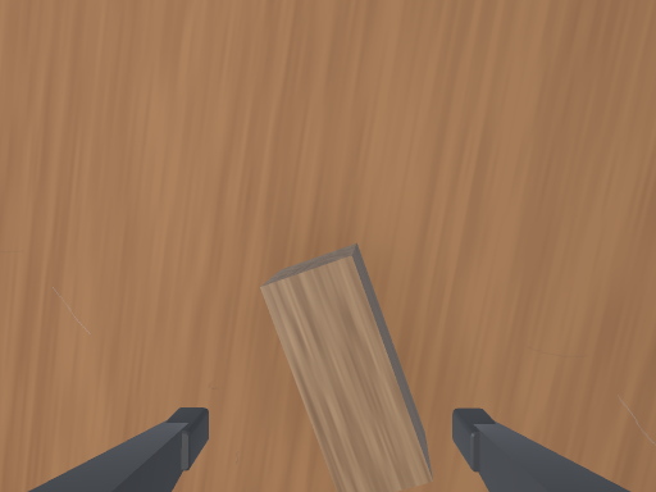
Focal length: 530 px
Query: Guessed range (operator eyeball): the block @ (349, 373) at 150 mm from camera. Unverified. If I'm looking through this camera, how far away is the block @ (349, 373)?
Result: 180 mm.
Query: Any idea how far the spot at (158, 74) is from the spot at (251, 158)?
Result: 50 mm.
